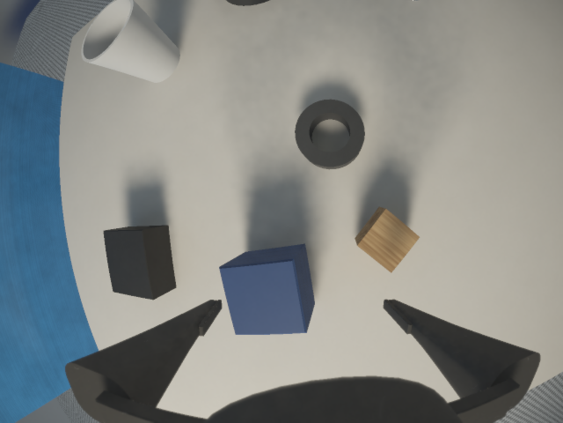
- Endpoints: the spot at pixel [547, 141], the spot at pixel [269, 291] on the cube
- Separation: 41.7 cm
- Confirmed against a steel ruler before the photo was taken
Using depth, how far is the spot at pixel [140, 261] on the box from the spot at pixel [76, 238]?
approximately 26.3 cm
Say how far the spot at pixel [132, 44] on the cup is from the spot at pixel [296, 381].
approximately 49 cm
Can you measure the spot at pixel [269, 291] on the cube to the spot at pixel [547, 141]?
41.7 cm
